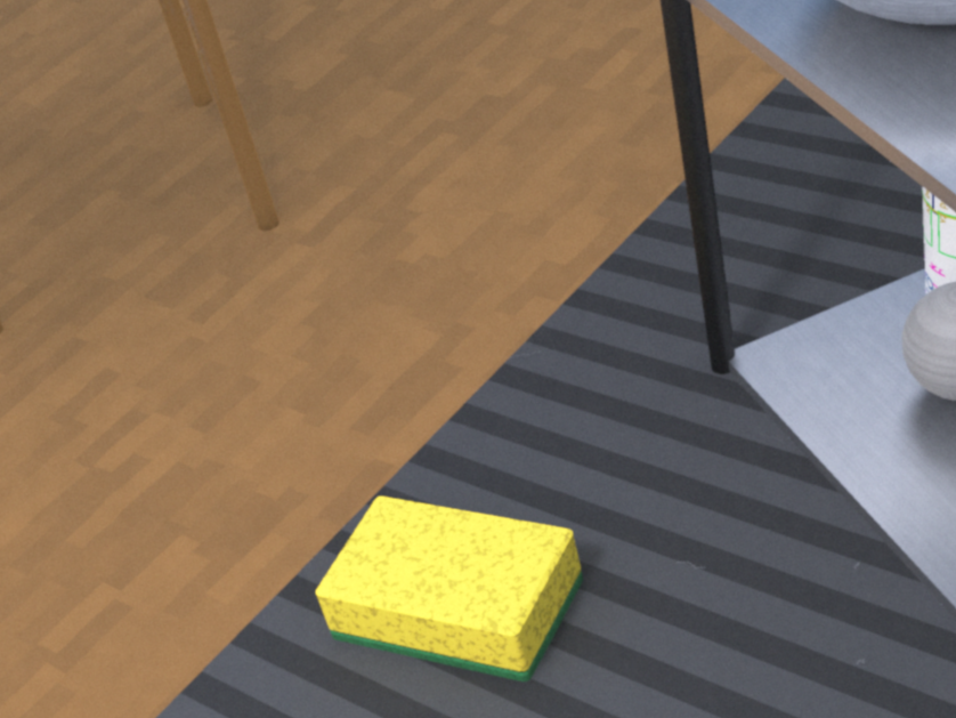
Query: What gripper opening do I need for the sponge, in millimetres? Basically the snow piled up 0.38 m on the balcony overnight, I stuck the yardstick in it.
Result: 73 mm
